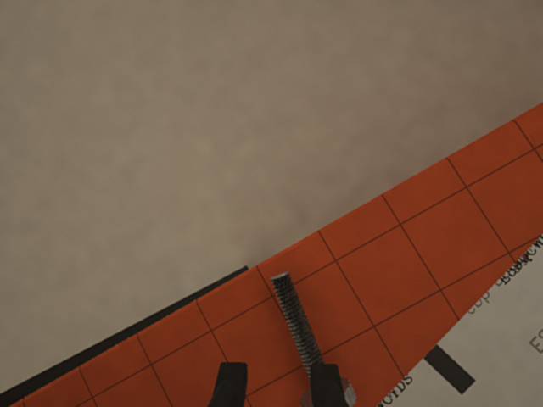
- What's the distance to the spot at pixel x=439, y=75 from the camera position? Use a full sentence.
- The camera depth at the spot at pixel x=439, y=75 is 1114 mm.
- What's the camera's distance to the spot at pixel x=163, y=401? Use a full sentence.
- The camera is separated from the spot at pixel x=163, y=401 by 220 mm.
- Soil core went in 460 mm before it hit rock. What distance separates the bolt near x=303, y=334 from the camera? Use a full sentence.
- The distance from the camera to the bolt near x=303, y=334 is 195 mm.
